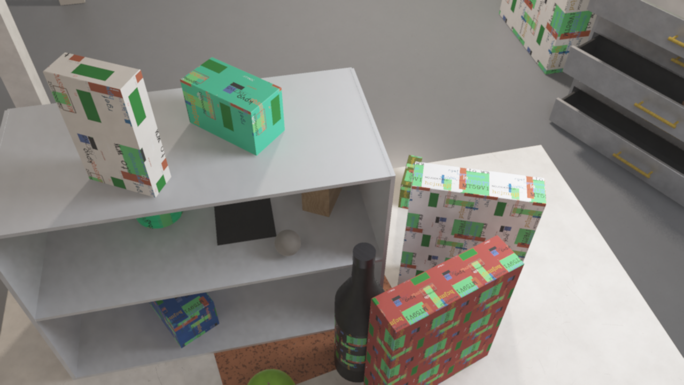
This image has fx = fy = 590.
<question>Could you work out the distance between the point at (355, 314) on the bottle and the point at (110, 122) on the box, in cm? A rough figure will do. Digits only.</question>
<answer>40</answer>
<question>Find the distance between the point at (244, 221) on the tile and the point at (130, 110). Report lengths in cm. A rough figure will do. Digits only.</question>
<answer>34</answer>
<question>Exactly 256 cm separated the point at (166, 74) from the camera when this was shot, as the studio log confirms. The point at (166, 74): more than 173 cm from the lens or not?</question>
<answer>yes</answer>
